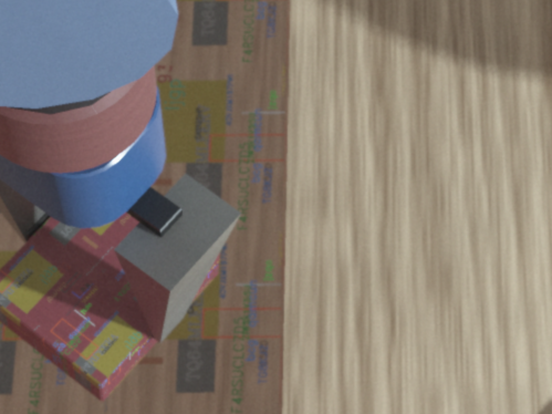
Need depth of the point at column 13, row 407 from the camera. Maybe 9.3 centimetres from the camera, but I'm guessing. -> Depth: 160.8 centimetres.
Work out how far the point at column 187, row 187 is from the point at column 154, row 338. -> About 11.8 centimetres, straight-line.
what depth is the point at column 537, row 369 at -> Approximately 92.3 centimetres.
